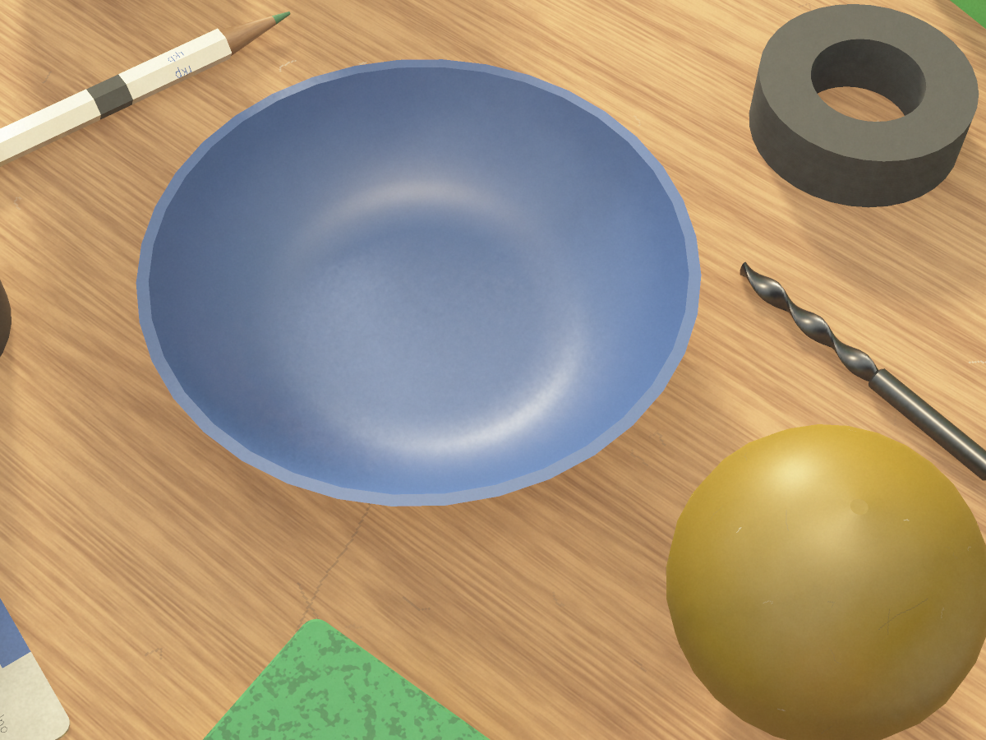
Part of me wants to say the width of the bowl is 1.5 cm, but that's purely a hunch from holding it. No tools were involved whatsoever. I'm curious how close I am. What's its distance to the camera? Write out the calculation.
True size ≈ 13.7 cm
Opposite edges: (136, 288), (700, 276)
Apparent size = √((700 − 136)² + (288 − 276)²) = 564 px
Focal length ≈ 1490 px
Distance = focal length × true size / apparent size = 1490 × 13.7 / 564 = 36.2 cm
